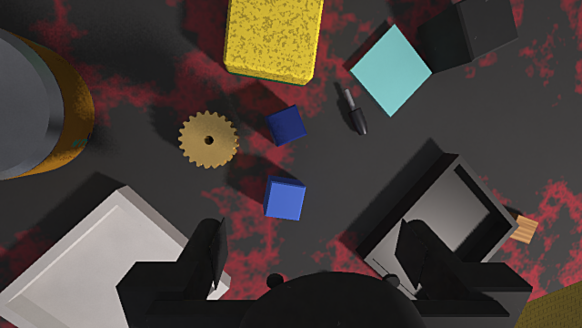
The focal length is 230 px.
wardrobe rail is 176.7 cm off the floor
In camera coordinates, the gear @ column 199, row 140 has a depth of 15.7 cm.
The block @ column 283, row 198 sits 16.5 cm from the camera.
